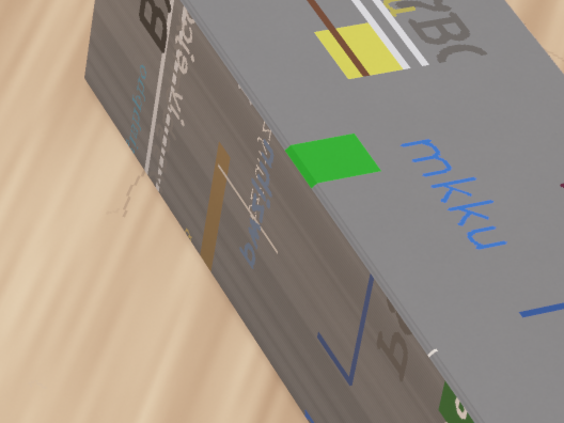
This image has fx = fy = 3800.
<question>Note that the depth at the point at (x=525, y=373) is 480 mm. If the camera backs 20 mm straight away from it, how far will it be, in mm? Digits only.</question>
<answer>500</answer>
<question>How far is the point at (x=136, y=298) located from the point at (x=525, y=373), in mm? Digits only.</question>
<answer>75</answer>
